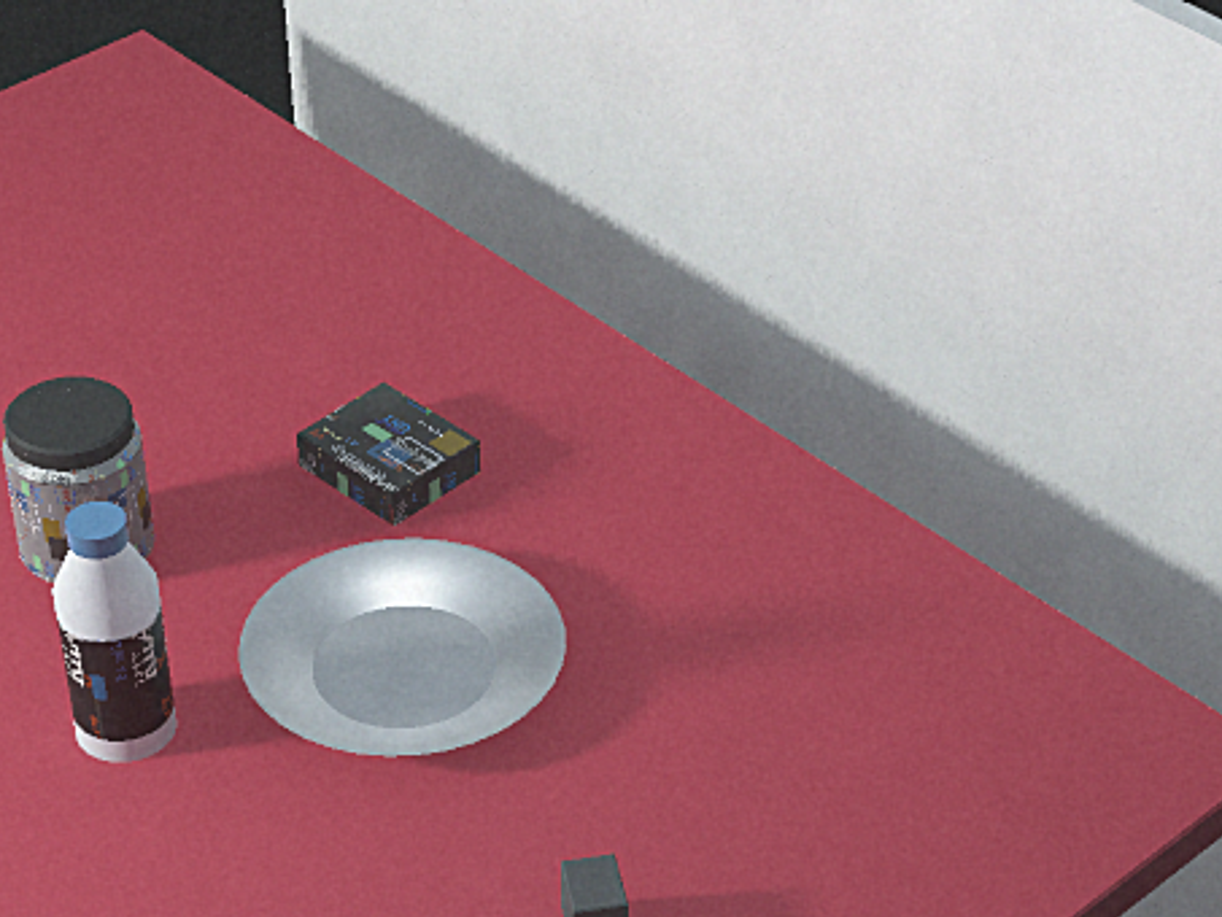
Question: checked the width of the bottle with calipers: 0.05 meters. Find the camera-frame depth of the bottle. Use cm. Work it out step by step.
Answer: True span = 5.0 cm (from the question)
Edge pixels: (60, 638), (164, 624)
Span in the image = sqrt((164 - 60)^2 + (638 - 624)^2) = 105 px
Focal length ≈ 3090 px
Depth = focal length * true span / span in the image = 3090 * 5.0 / 105 = 147.1 cm
